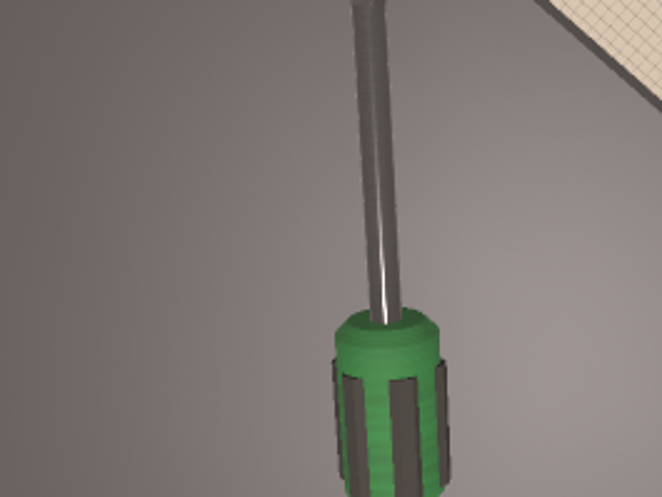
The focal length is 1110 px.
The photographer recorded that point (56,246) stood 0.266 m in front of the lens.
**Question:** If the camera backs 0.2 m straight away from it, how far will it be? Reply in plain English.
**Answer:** That comes to 0.466 m.

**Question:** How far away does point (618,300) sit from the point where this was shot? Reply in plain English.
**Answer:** That's 0.247 m.

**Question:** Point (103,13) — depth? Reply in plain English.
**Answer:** That's 0.25 m.

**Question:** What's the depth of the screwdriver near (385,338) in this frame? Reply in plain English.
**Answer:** The camera is 0.235 m from the screwdriver near (385,338).

